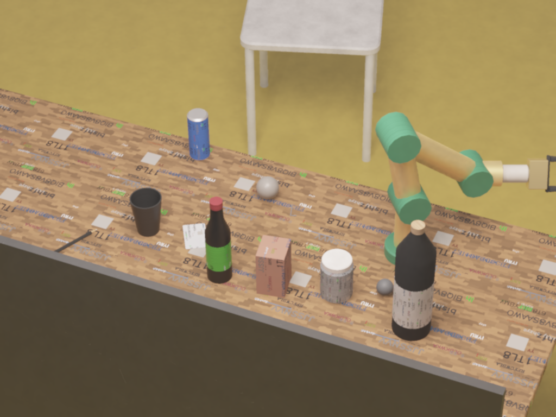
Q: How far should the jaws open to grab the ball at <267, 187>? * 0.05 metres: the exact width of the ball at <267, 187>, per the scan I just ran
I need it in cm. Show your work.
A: True size ≈ 5.0 cm (as stated)
Answer: 5.0 cm
